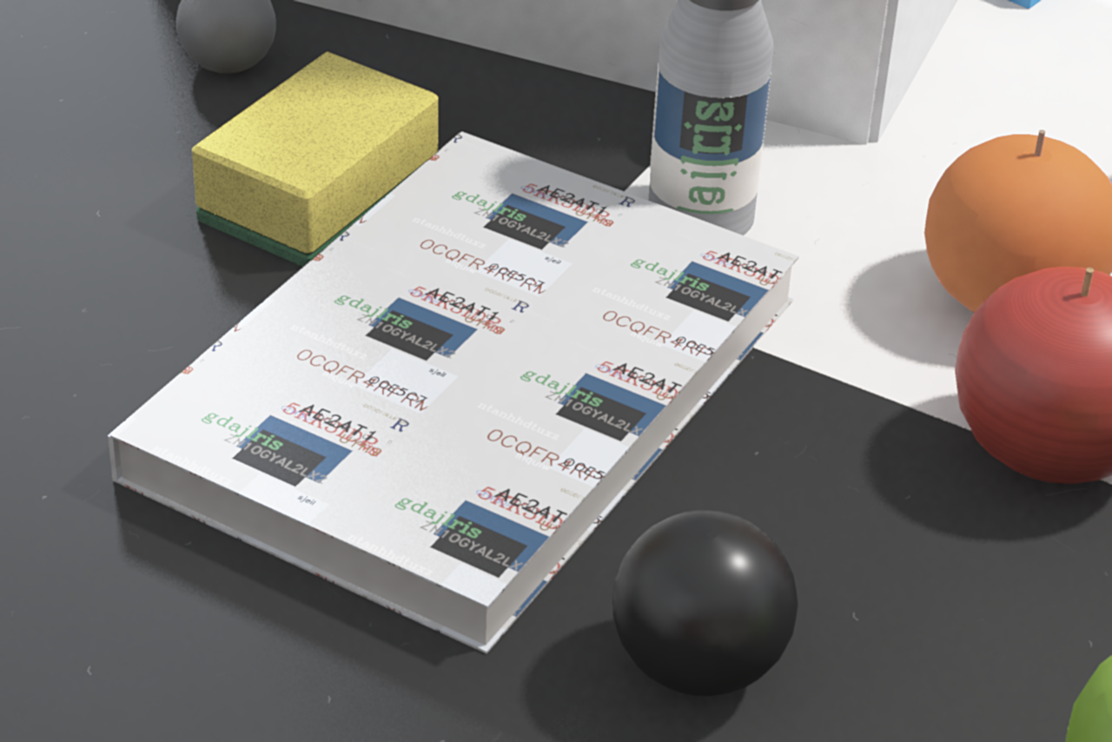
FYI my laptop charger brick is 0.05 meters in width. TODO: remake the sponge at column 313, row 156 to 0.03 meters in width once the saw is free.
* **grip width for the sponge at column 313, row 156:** 0.06 meters
